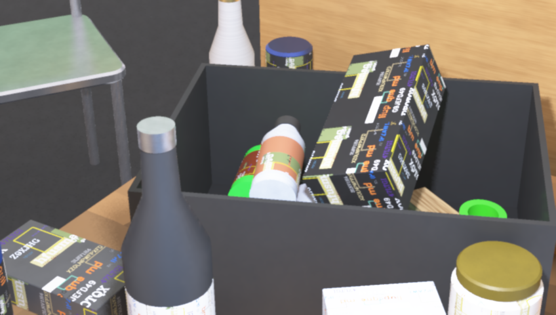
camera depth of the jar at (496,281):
82.9 centimeters
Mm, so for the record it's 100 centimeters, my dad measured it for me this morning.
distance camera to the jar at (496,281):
100 centimeters
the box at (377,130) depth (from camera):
118.3 centimeters
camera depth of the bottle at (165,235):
95.2 centimeters
